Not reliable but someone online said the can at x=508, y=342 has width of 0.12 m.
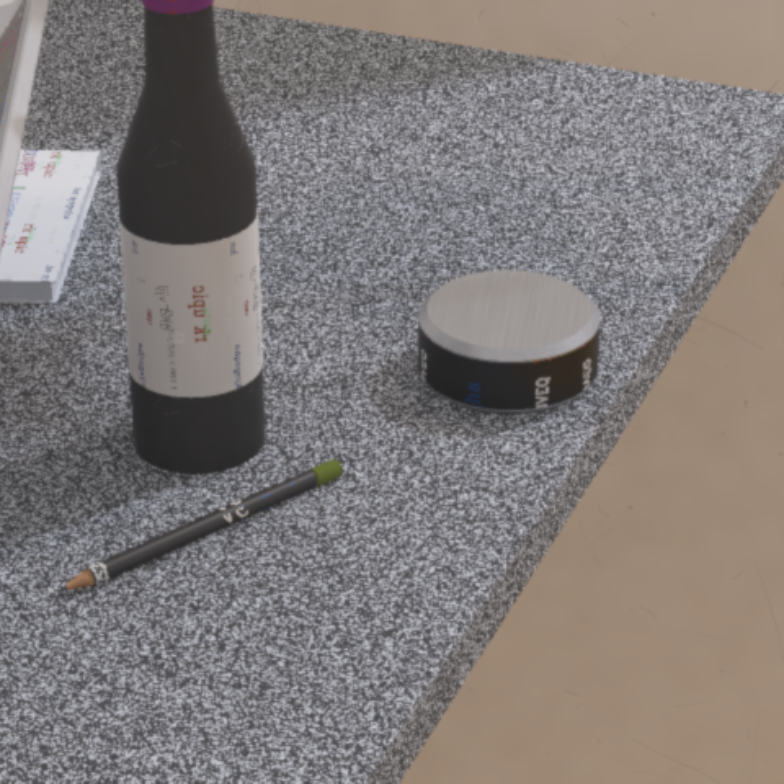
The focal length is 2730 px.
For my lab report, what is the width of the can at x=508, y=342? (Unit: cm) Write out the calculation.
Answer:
Distance: about 126.1 cm
Edges: (418, 342), (598, 342)
Size in the image = 598 - 418 = 180 px
True size = distance * size in the image / focal length = 126.1 * 180 / 2730 = 8.3 cm
